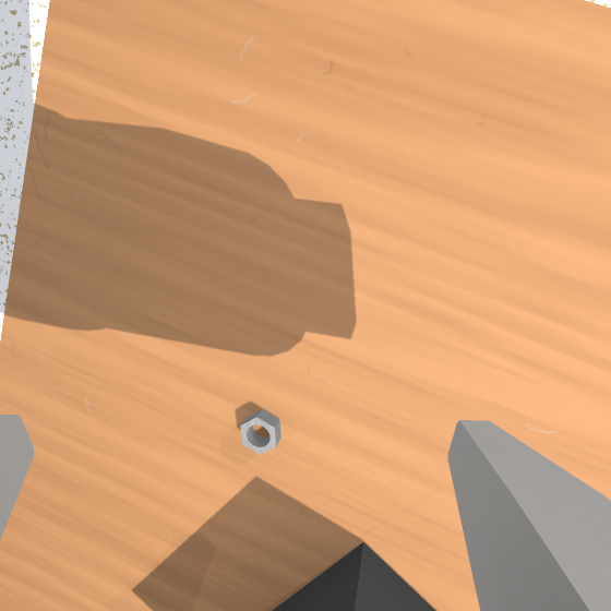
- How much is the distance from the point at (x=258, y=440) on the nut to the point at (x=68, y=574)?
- 127mm
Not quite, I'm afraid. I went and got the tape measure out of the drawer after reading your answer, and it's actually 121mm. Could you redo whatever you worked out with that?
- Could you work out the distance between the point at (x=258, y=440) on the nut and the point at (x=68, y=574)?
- 121mm
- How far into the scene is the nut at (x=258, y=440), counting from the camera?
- 159mm
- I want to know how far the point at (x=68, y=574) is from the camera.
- 200mm
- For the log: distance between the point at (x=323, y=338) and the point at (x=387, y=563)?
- 86mm
